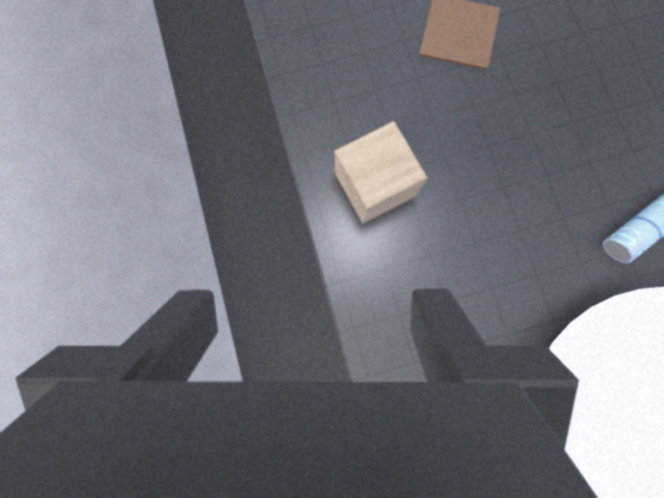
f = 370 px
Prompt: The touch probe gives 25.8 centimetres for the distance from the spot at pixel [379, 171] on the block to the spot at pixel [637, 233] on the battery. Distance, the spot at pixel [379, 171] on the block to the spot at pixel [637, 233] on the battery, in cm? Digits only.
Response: 25.8

